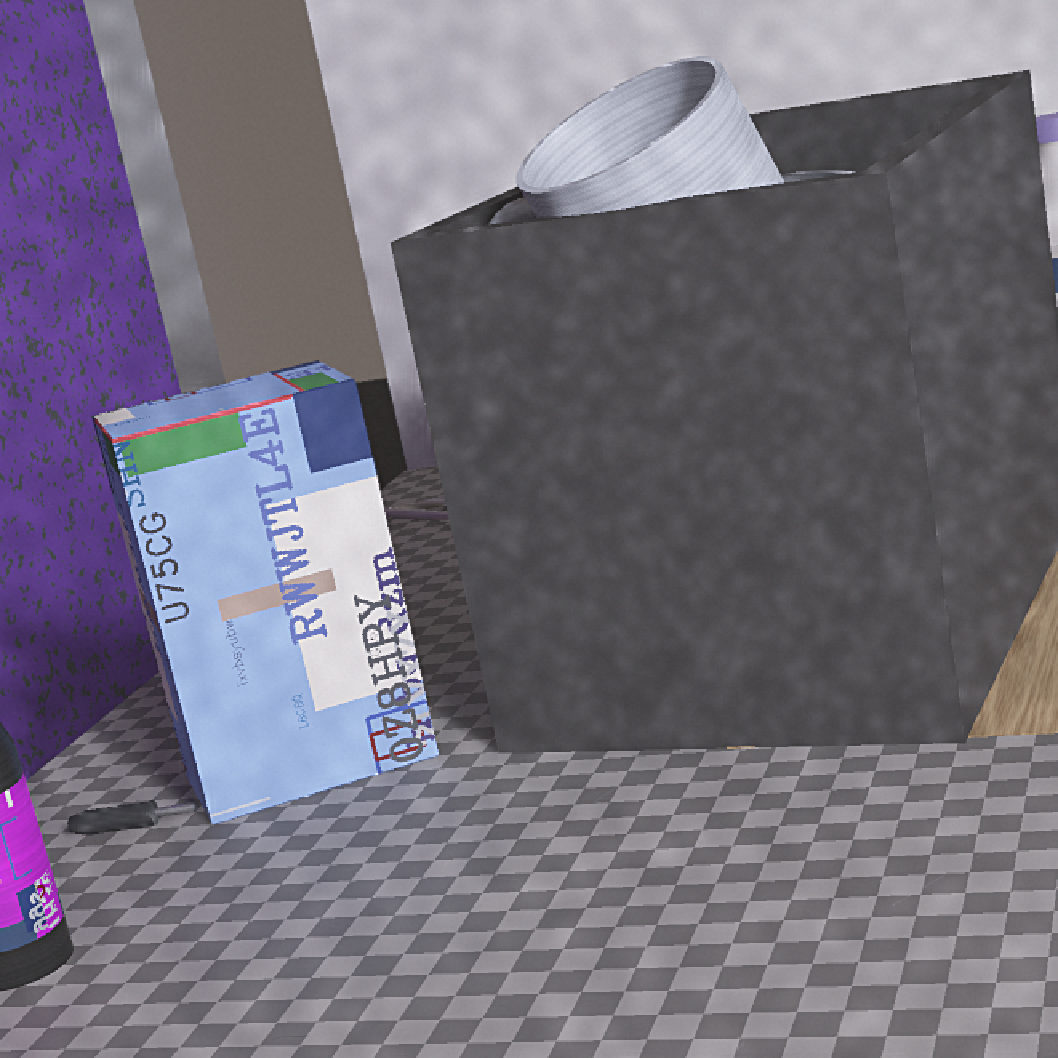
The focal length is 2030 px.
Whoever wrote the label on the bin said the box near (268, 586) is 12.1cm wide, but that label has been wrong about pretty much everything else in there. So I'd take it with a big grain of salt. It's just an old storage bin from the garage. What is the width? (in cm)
10.5cm

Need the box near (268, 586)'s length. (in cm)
17.6cm

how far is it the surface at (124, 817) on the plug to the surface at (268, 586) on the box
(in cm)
11.9cm

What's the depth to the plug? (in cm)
85.5cm

